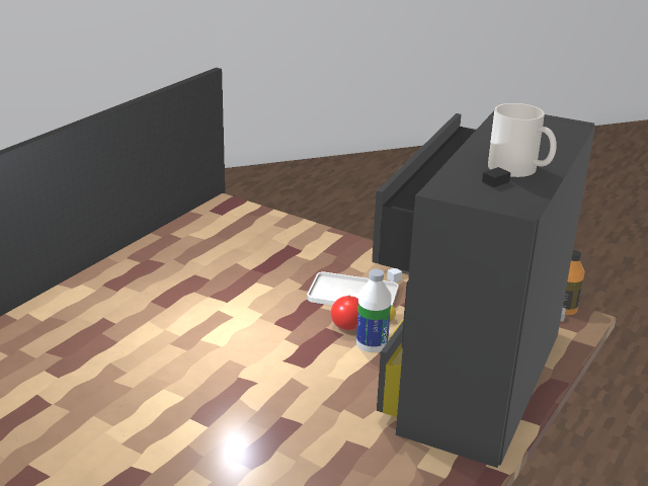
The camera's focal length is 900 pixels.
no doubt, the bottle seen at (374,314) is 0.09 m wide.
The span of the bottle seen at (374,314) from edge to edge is 0.09 m.
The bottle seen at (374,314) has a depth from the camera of 2.58 m.
